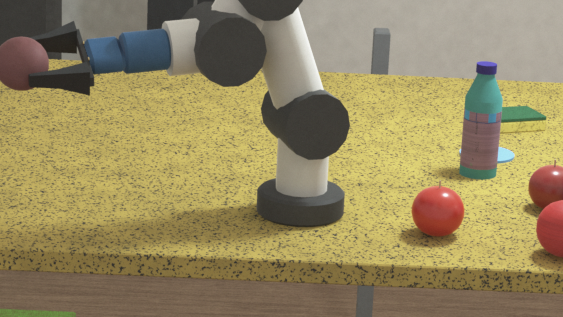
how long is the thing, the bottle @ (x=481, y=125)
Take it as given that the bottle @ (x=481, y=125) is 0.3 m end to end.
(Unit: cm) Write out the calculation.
Physical size = 30.0 cm (as stated)
Answer: 30.0 cm
